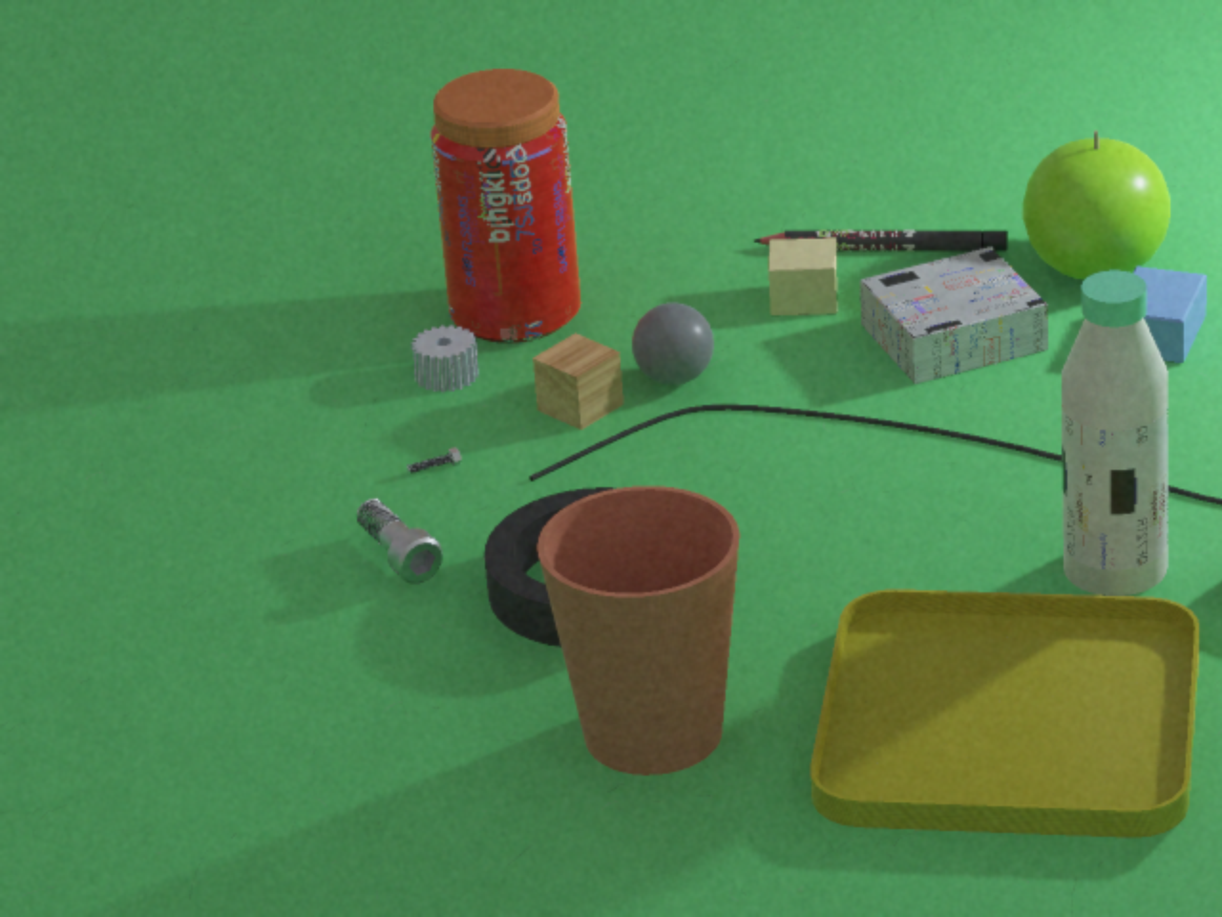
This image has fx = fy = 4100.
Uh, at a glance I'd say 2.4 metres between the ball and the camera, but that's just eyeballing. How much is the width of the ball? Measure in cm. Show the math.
Depth: about 211.7 cm
Edge pixels: (643, 373), (700, 316)
Size in the image = sqrt((700 - 643)^2 + (373 - 316)^2) = 81 px
Real size = depth * size in the image / focal length = 211.7 * 81 / 4100 = 4.2 cm
